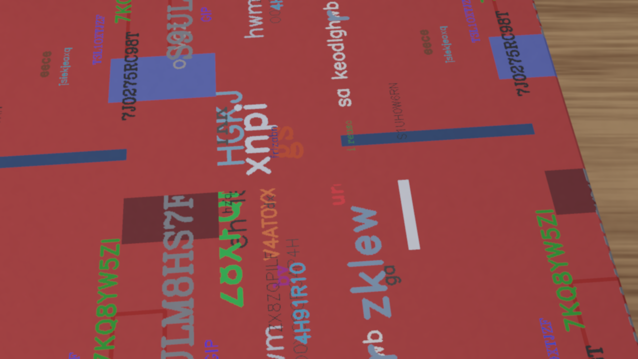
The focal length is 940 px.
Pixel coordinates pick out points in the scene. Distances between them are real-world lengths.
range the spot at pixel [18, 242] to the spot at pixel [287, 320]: 7 centimetres
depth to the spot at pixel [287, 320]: 20 centimetres
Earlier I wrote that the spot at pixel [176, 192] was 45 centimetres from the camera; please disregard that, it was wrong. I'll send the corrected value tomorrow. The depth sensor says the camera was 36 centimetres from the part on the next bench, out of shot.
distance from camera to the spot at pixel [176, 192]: 22 centimetres
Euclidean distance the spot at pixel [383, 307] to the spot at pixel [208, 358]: 4 centimetres
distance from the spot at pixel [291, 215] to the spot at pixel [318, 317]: 3 centimetres
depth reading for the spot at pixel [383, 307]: 21 centimetres
